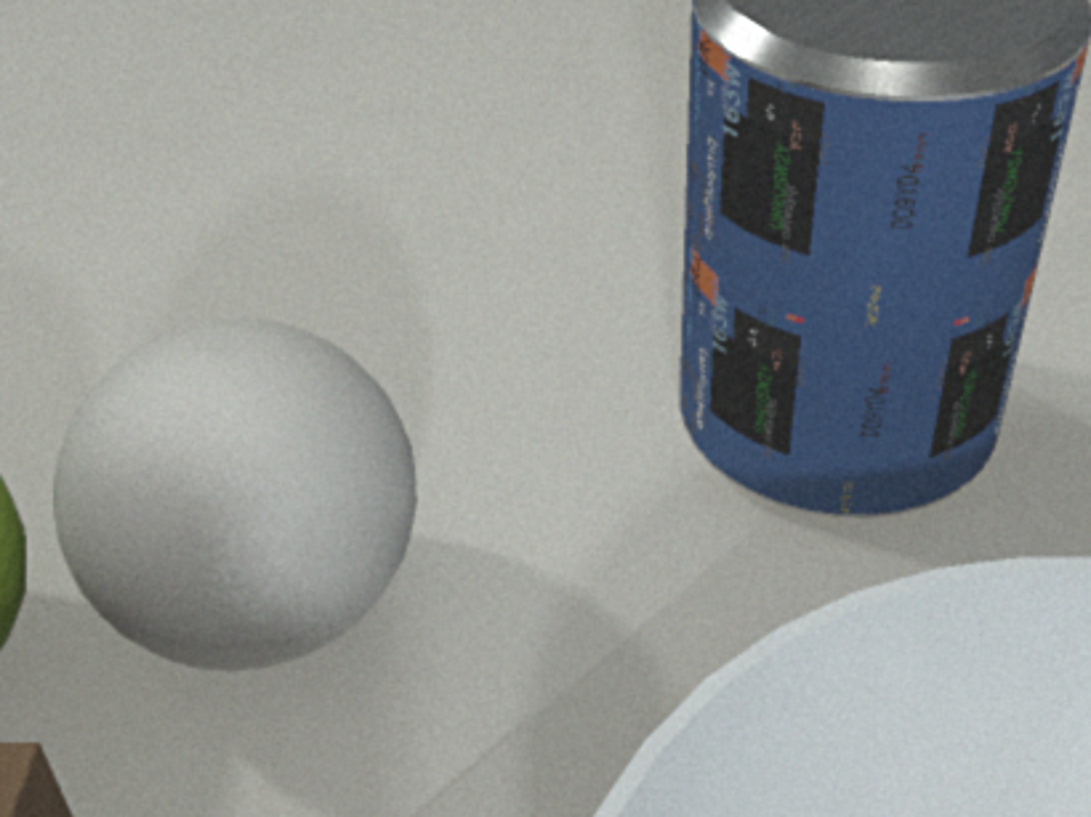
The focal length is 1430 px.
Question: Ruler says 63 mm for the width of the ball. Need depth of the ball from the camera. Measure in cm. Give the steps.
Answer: Physical span: about 6.3 cm (as stated)
Edge pixels: (54, 494), (416, 494)
Apparent span = 416 - 54 = 362 px
Depth = focal length * physical span / apparent span = 1430 * 6.3 / 362 = 24.9 cm
